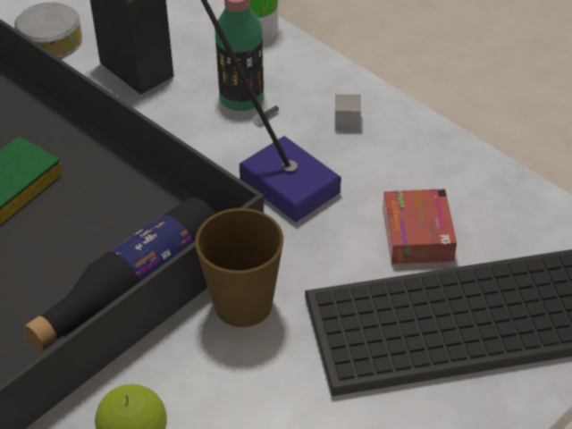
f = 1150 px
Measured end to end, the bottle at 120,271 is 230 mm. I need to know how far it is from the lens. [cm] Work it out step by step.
True size = 23.0 cm (given)
Edge pixels: (27, 337), (206, 205)
Apparent size = sqrt((206 - 27)^2 + (337 - 205)^2) = 222 px
Depth = focal length * true size / apparent size = 1150 * 23.0 / 222 = 119.1 cm
